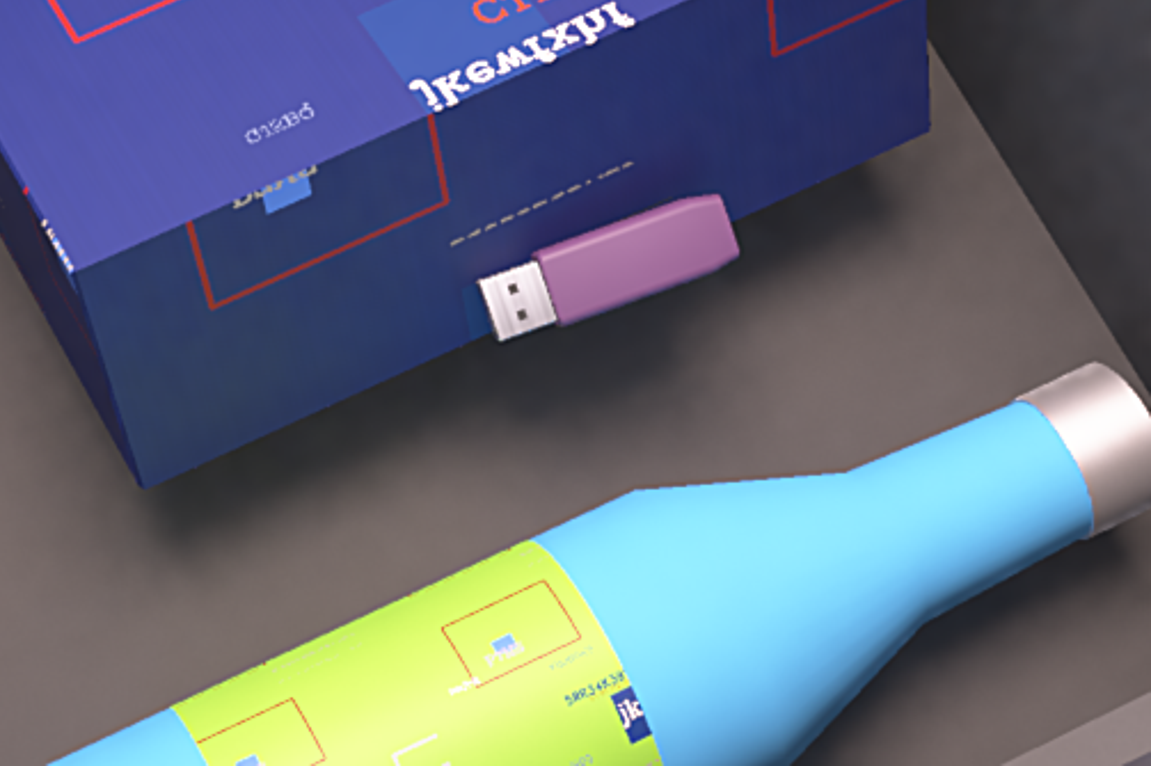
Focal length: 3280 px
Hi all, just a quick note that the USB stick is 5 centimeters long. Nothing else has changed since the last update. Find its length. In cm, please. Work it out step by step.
Real size ≈ 5.0 cm (as stated)
No estimate is needed, so the answer is 5.0 cm.
